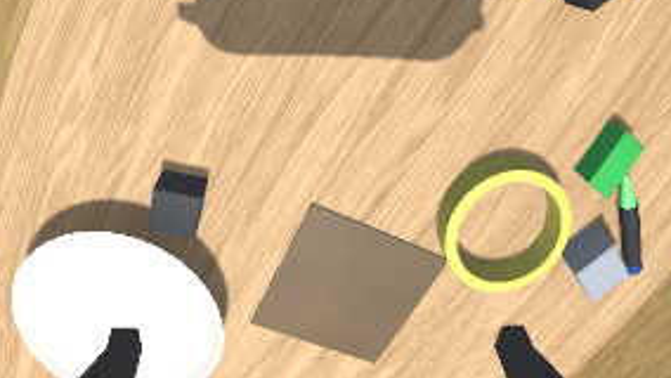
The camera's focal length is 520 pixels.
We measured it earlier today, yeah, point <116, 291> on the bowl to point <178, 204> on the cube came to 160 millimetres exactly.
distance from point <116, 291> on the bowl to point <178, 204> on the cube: 160 millimetres
